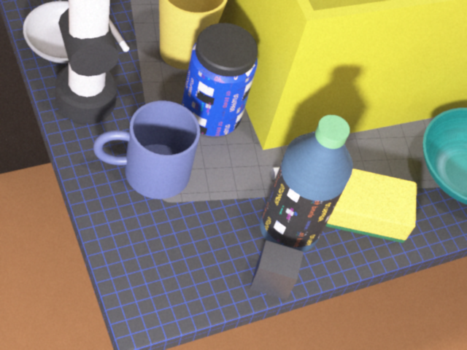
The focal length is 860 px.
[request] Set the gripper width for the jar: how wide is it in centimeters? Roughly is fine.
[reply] 7 centimetres
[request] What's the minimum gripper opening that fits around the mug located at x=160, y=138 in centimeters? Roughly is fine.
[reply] 9 centimetres
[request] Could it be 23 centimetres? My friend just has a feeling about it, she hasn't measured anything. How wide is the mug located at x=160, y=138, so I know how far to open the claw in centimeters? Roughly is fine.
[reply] 9 centimetres
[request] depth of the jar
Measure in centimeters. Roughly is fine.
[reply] 92 centimetres
